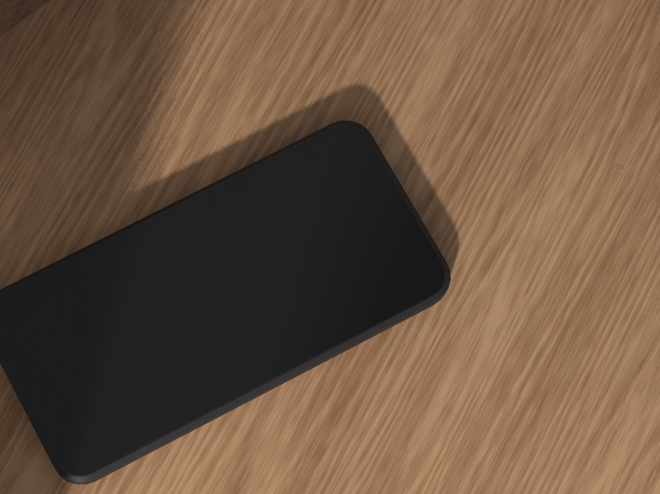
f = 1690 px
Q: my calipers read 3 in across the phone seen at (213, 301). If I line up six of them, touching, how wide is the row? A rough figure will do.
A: 18 in
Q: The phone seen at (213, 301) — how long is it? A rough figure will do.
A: 6 in
